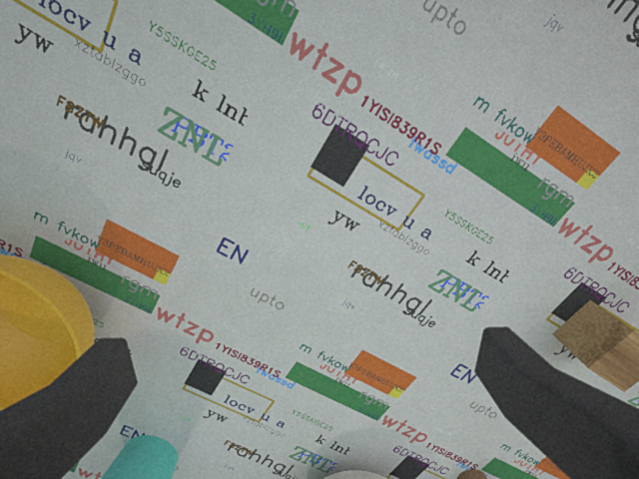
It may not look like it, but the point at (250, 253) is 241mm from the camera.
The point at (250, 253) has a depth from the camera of 241mm.
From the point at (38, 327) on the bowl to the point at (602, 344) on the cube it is 423mm.
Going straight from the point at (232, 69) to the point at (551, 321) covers 296mm.
